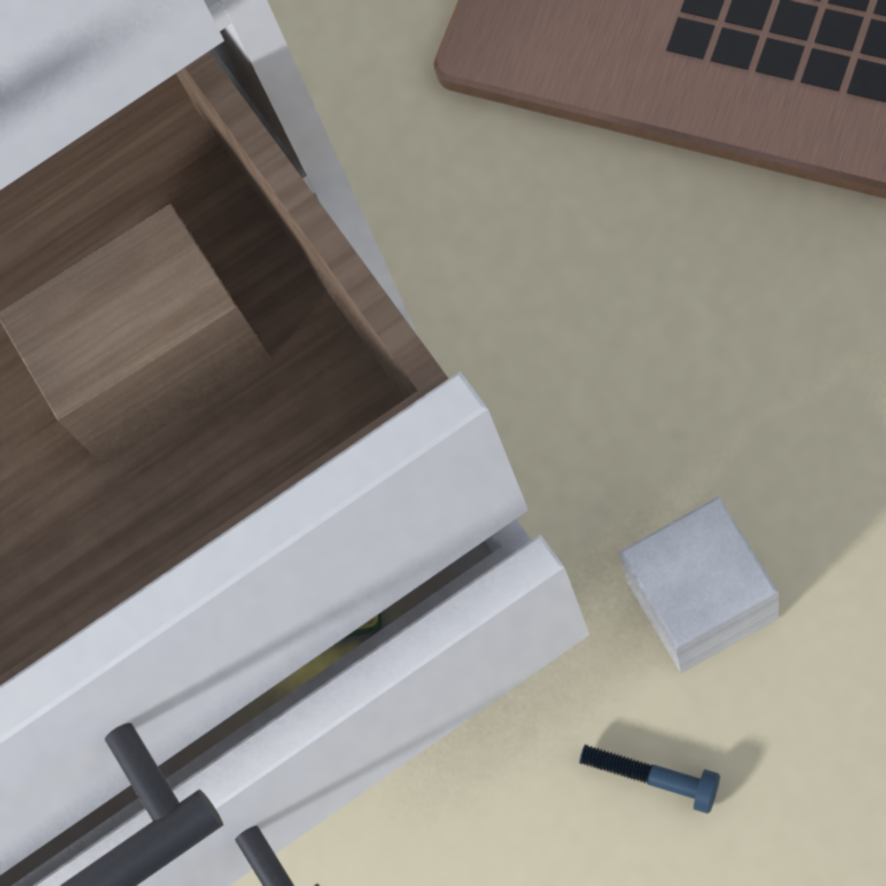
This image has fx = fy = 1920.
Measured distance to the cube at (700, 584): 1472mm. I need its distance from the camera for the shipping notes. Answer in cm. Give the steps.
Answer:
Depth = 147.2 cm, as given
Answer: 147.2 cm
